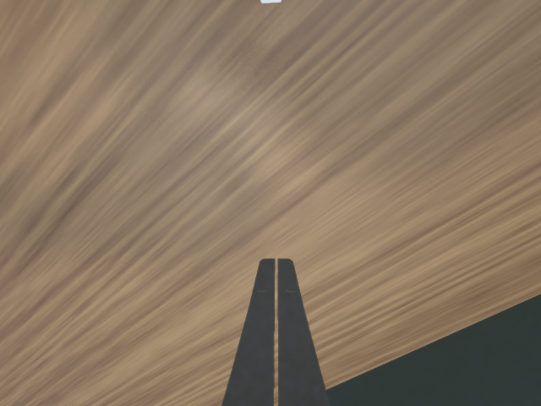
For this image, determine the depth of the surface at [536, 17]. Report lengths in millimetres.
136 millimeters
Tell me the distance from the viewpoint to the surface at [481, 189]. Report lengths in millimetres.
178 millimeters
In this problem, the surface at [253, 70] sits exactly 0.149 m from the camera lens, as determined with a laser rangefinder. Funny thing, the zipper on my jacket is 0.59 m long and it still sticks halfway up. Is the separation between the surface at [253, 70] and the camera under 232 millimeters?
yes
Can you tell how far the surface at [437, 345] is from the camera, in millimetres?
503 millimeters
